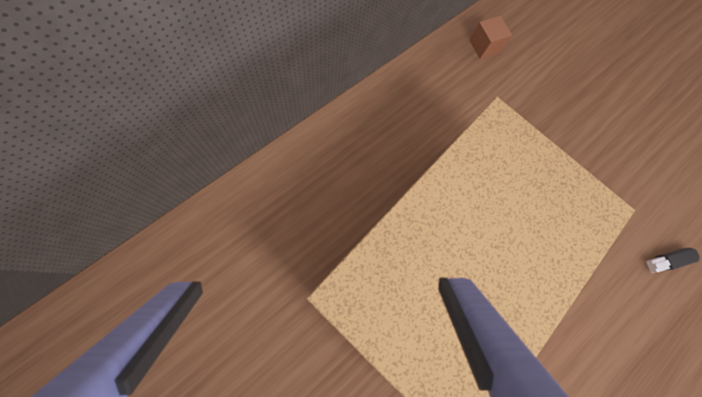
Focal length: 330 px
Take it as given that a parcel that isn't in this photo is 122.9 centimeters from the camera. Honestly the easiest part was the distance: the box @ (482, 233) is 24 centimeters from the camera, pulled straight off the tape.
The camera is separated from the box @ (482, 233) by 24 centimeters.
